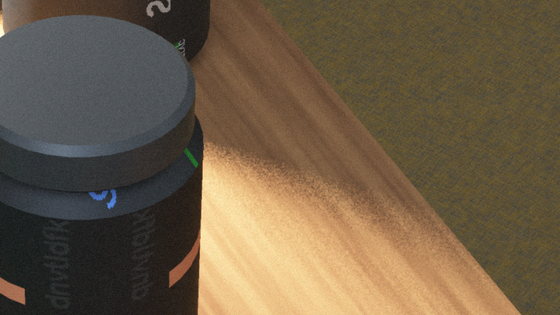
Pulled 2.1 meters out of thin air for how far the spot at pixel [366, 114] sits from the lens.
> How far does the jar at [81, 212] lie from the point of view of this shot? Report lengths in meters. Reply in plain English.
The range from the camera to the jar at [81, 212] is 0.571 meters.
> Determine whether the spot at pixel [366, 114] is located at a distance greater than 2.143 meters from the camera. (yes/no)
Yes
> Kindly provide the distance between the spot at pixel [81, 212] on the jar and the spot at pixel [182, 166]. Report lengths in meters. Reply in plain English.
The straight-line distance between the spot at pixel [81, 212] on the jar and the spot at pixel [182, 166] is 0.03 meters.
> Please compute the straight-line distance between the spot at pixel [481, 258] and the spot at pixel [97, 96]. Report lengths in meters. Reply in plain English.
The Euclidean distance from the spot at pixel [481, 258] to the spot at pixel [97, 96] measures 1.951 meters.
